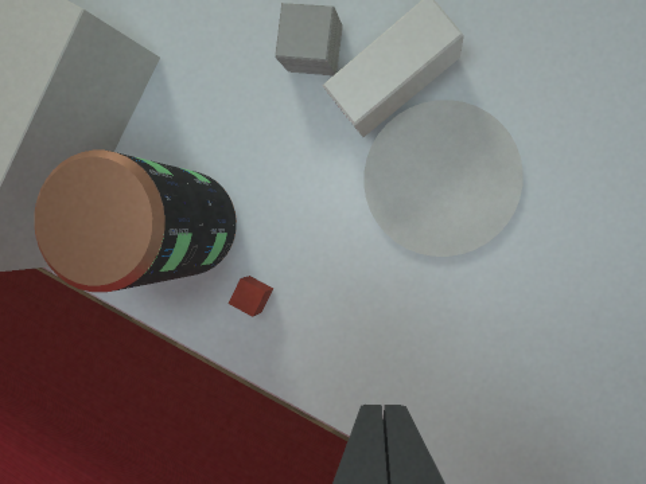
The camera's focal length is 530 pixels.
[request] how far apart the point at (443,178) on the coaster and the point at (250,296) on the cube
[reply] Just about 15 centimetres.
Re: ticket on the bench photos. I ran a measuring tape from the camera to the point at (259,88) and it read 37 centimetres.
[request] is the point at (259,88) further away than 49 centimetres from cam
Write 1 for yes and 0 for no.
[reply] 0
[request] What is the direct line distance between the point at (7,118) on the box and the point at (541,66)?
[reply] It comes to 32 centimetres.
